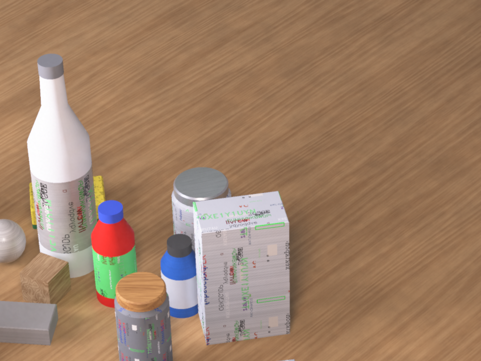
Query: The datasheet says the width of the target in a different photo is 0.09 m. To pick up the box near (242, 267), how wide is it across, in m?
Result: 0.11 m
